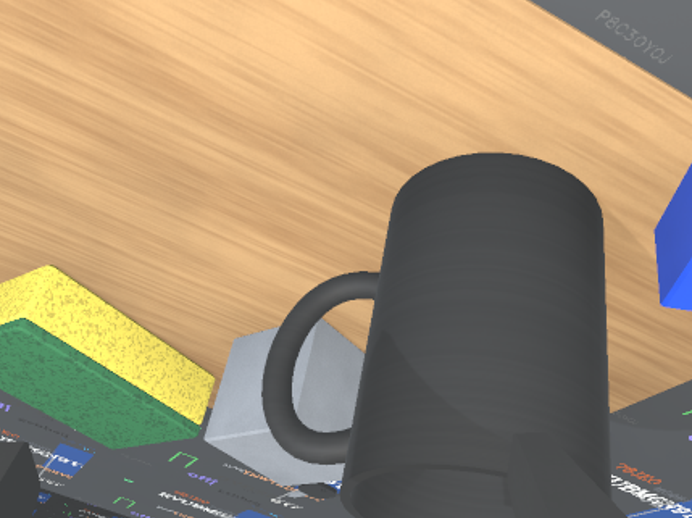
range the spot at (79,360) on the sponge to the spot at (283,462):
10 cm
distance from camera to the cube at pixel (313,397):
31 cm
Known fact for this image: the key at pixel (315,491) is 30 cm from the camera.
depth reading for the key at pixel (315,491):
30 cm
